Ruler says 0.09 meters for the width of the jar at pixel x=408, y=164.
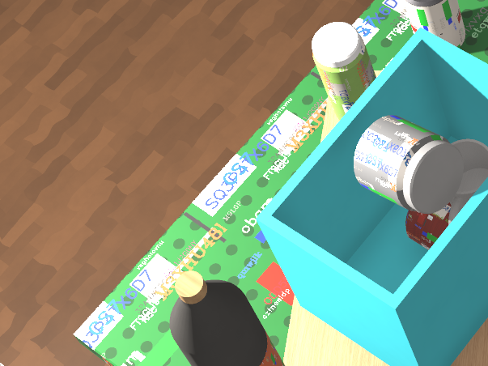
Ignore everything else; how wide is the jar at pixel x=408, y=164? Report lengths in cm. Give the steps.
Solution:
Actual size ≈ 9.0 cm (your figure)
So the width is 9.0 cm.
